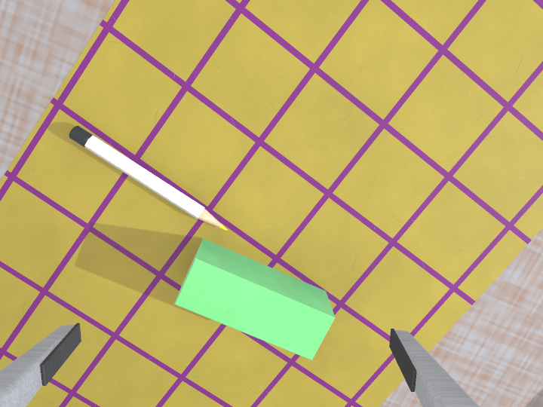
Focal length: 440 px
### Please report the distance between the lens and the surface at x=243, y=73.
28.1 centimetres

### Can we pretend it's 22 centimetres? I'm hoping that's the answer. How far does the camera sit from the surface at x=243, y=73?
28.1 centimetres

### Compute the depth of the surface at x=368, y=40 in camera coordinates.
27.8 centimetres

